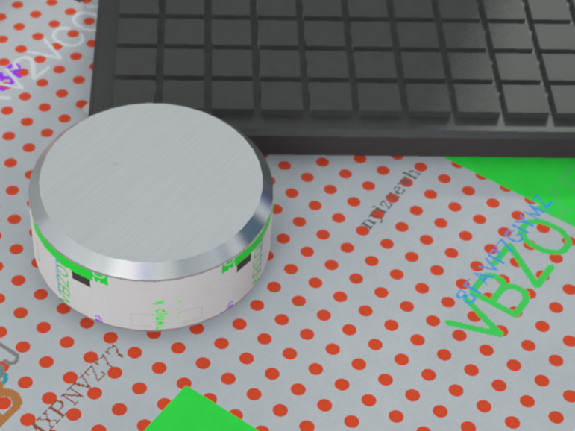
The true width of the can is 8.2 centimeters.
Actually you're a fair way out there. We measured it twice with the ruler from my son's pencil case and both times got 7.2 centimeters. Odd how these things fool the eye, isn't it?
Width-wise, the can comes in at 7.2 centimeters.
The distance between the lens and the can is 40.5 centimeters.
